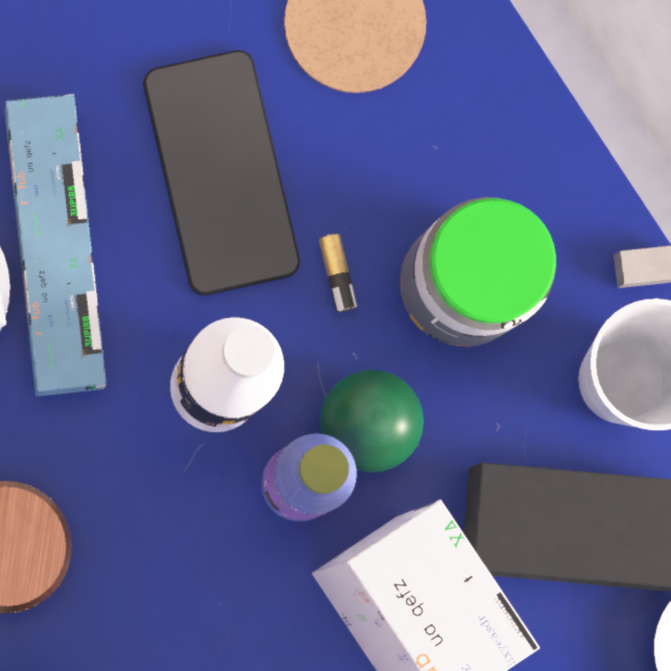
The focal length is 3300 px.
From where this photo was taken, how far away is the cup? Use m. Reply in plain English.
The cup has a depth from the camera of 2.18 meters.
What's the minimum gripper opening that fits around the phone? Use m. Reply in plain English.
The span of the phone from edge to edge is 0.07 meters.
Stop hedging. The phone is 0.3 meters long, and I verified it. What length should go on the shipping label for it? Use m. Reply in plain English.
The longest visible dimension of the phone is 0.3 meters.
